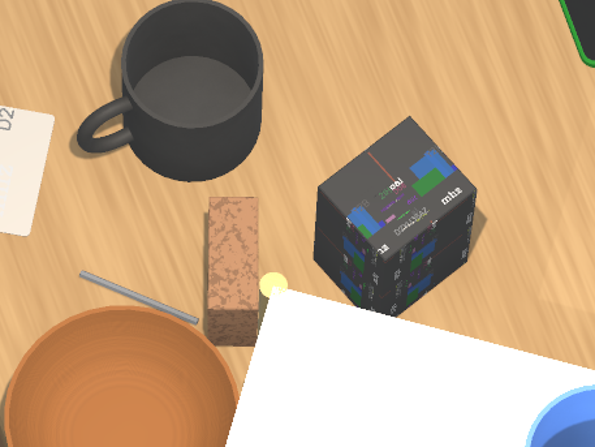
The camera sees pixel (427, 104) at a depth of 10.7ft.
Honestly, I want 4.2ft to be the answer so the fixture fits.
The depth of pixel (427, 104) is 10.7ft.
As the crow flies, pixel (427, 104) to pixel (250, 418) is 1.4ft.
